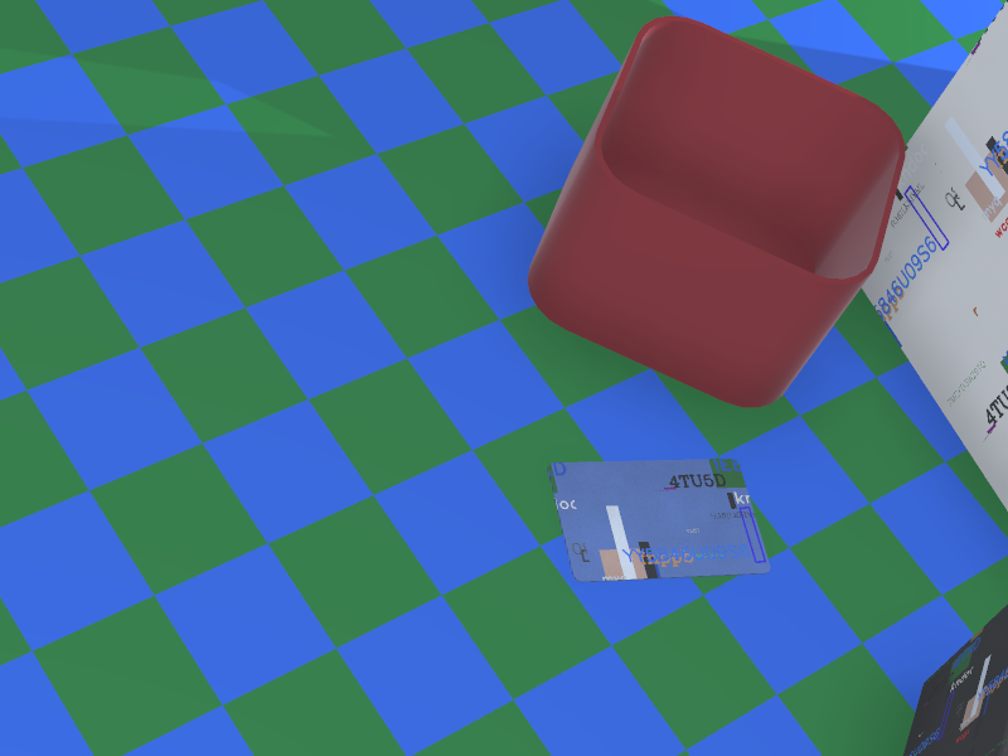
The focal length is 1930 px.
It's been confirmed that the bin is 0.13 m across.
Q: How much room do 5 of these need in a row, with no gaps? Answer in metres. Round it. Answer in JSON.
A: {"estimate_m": 0.65}
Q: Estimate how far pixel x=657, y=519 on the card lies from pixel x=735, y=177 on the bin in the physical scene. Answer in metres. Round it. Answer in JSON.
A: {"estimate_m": 0.19}
